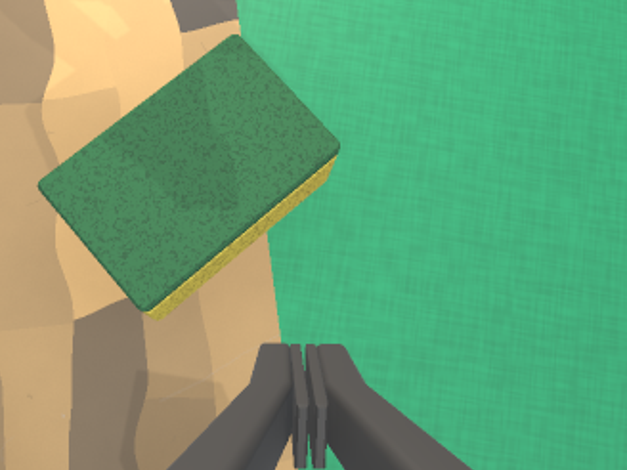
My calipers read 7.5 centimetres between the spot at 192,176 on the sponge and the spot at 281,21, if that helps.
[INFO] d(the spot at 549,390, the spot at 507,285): 3.3 centimetres.
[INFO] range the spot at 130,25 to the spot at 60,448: 13.3 centimetres.
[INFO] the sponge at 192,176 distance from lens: 16.5 centimetres.
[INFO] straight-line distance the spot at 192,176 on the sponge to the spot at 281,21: 7.5 centimetres.
